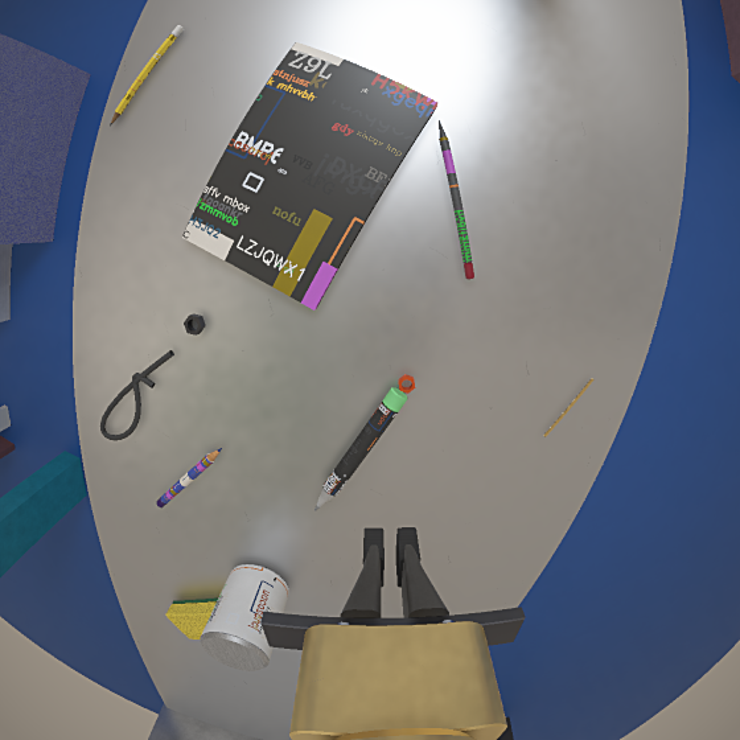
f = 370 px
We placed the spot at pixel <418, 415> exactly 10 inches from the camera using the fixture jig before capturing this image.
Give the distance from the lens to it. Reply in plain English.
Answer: The depth is 10 inches.
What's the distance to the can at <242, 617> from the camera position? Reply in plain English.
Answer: The depth is 9.5 inches.
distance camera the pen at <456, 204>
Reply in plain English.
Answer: It's 8.2 inches away.
